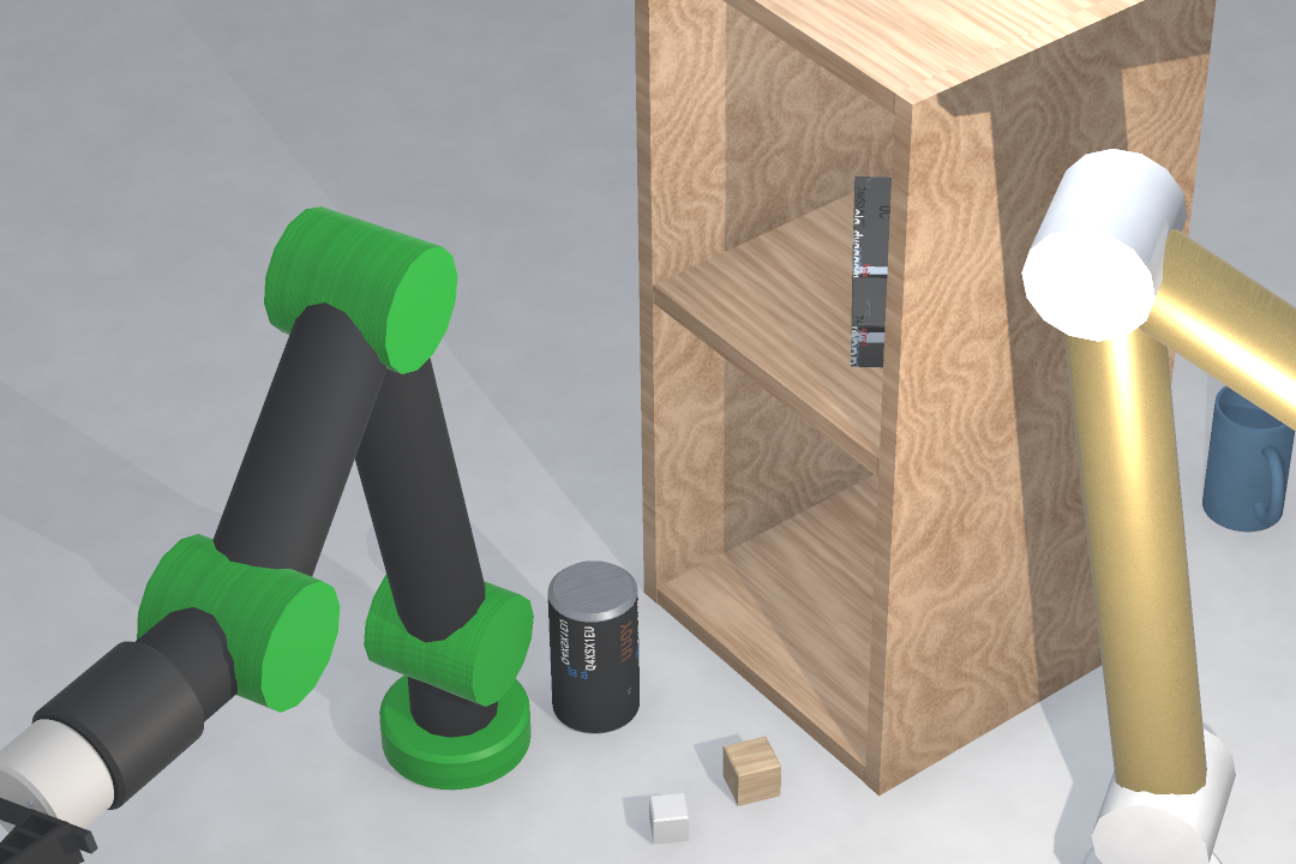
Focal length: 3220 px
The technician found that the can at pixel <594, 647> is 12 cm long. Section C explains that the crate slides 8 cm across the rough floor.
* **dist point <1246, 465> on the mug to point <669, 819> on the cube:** 52 cm
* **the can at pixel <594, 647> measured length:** 12 cm
